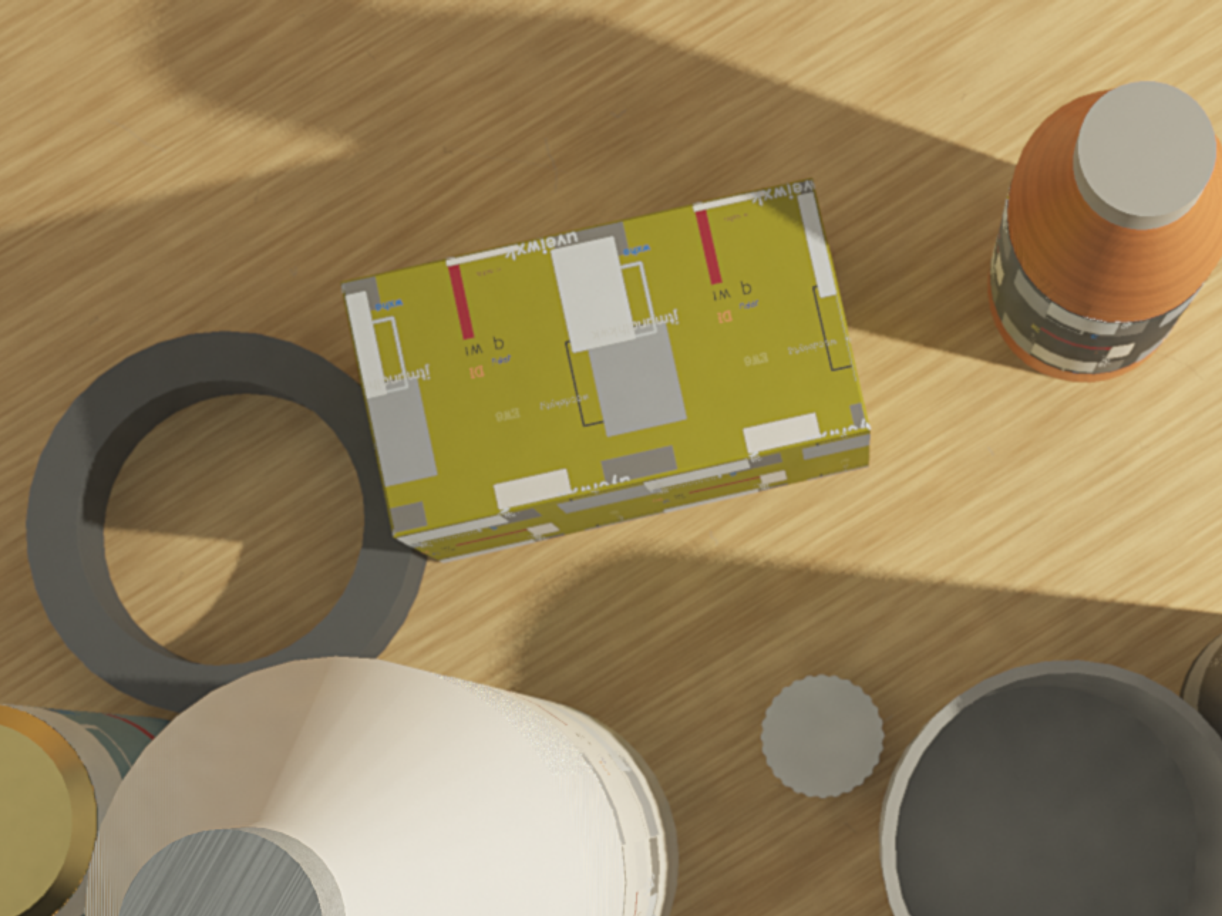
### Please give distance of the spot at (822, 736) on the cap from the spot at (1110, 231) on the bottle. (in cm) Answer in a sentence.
My estimate is 17.3 cm.

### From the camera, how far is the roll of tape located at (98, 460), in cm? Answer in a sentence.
That's 65.7 cm.

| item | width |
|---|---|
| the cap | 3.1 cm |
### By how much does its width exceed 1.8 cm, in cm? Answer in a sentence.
It works out to 1.3 cm.

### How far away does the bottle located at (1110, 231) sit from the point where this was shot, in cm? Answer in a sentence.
It's 54.6 cm away.

